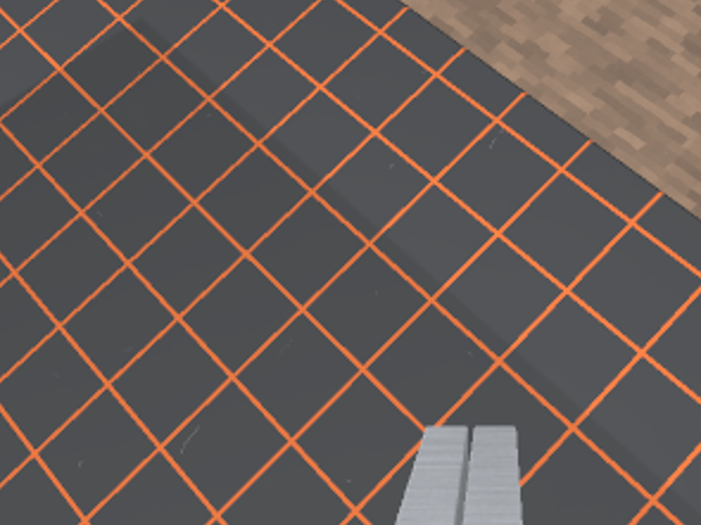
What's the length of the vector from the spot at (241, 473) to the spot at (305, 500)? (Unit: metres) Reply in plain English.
Straight line: 0.037 m.

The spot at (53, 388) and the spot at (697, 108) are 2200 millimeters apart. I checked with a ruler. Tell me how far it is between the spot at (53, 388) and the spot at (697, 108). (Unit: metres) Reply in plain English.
Based on your figure, 2.2 m.

